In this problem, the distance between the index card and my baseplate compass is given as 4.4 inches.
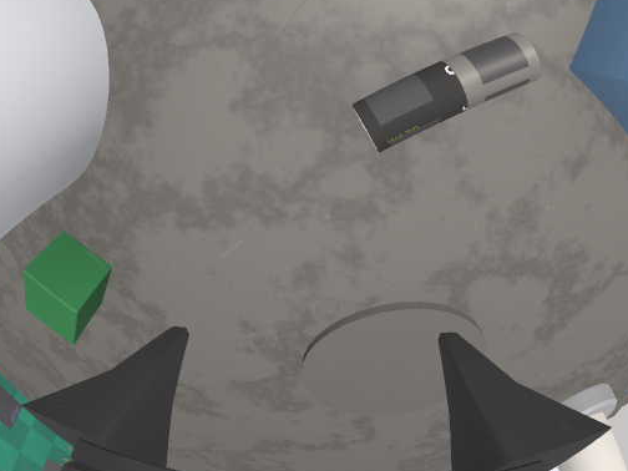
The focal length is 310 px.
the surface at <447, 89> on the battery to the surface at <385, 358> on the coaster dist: 4 inches
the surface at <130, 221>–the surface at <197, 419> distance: 6 inches
